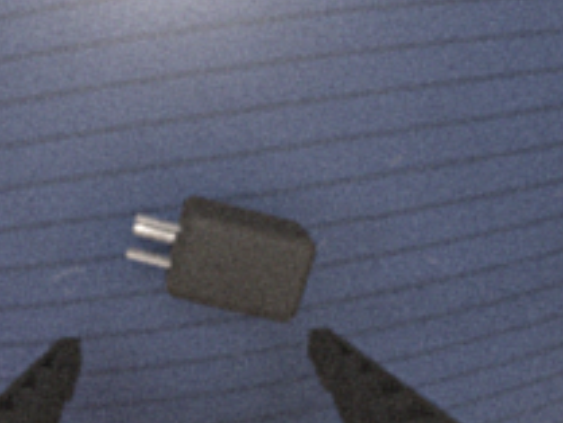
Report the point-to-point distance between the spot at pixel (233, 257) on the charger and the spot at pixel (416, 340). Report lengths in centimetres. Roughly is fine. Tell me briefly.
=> 10 cm
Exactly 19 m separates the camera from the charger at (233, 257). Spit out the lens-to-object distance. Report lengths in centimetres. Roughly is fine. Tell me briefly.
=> Roughly 19 cm. The 19 m figure must have the wrong number or unit.
